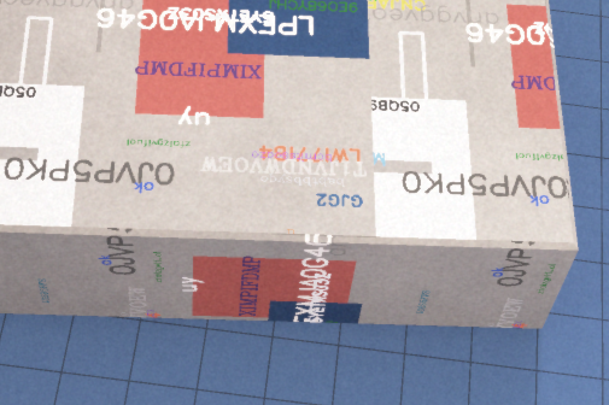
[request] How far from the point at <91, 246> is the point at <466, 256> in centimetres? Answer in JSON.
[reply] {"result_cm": 5.4}
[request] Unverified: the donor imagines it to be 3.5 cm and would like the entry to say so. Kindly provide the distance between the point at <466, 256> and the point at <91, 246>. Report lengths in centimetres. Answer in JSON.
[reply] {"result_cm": 5.4}
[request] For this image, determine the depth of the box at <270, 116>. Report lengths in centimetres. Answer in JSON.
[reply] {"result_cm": 22}
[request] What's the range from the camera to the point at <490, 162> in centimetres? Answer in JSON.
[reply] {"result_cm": 21.8}
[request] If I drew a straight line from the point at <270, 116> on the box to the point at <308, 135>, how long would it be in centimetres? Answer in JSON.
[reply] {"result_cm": 0.6}
